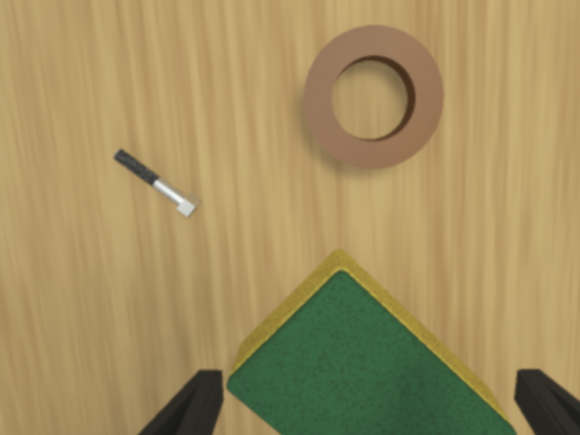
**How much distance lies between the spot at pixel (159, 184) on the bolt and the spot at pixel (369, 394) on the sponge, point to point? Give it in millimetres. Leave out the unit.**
120

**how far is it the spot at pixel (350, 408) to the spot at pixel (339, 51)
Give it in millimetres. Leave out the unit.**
138

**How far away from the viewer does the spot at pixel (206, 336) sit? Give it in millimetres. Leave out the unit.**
227

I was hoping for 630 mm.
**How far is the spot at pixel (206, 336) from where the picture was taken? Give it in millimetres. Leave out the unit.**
227

